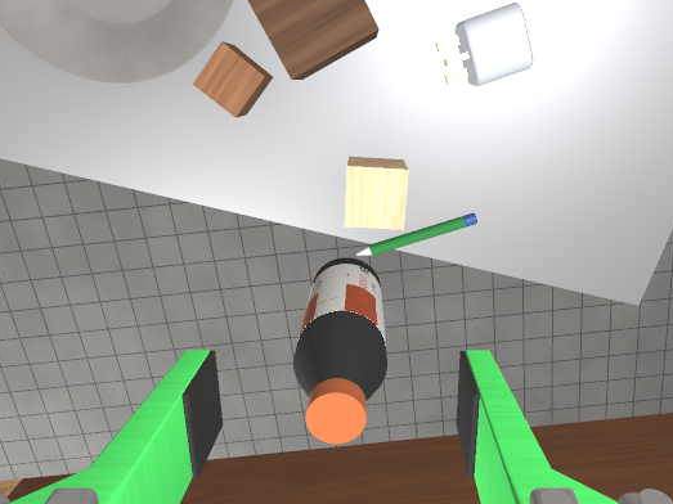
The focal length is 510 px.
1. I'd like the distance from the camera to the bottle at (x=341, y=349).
~28.1 cm
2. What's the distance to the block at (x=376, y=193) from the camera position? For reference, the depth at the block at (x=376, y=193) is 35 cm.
35 cm
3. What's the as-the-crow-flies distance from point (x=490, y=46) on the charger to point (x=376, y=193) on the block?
~11.9 cm
